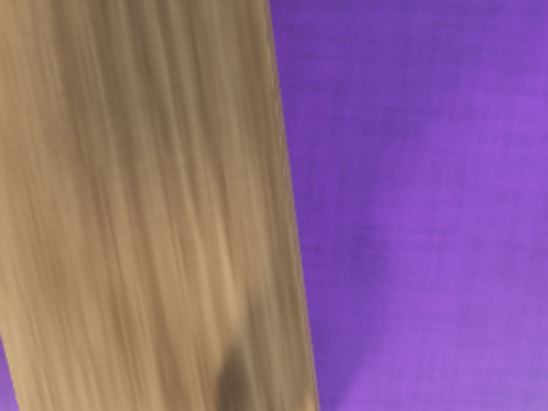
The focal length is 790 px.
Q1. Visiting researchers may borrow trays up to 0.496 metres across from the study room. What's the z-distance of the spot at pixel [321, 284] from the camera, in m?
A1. Around 0.174 metres.

